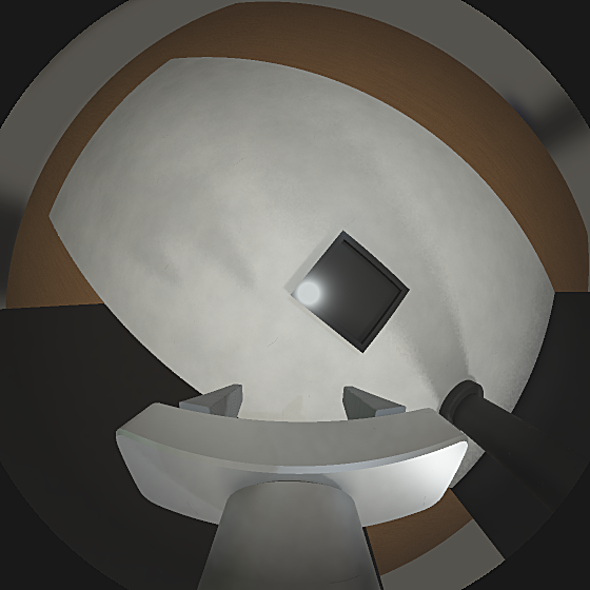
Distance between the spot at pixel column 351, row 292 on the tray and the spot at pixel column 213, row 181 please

22.5 centimeters

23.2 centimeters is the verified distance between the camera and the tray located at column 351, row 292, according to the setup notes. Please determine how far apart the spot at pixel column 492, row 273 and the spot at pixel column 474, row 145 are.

195.5 centimeters

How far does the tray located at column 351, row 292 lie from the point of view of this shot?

23.2 centimeters

